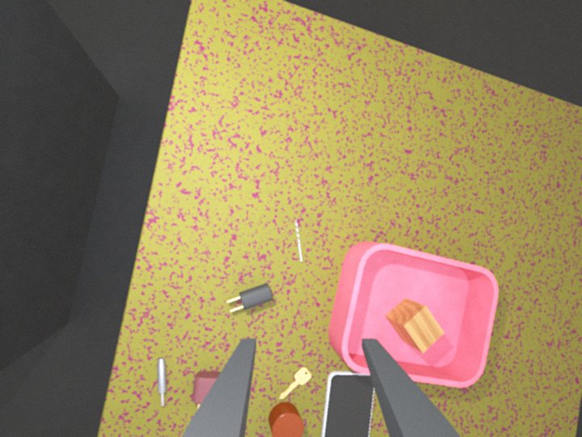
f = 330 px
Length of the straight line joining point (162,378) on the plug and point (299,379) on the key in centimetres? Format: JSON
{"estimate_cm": 17.9}
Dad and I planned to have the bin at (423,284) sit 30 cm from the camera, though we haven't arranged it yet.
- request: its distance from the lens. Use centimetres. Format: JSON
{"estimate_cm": 50.1}
